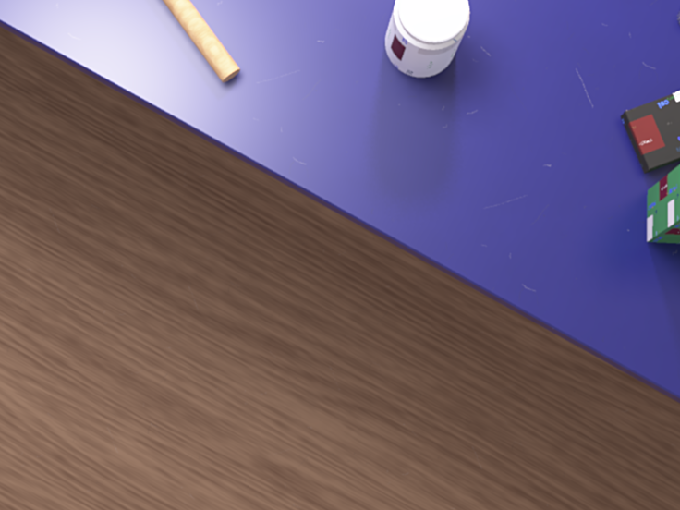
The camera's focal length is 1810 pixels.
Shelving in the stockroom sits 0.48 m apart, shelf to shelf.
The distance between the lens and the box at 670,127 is 2.02 m.
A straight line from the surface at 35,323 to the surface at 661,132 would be 1.16 m long.
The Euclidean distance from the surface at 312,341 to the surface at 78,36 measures 0.91 m.
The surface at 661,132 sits 2.02 m from the camera.
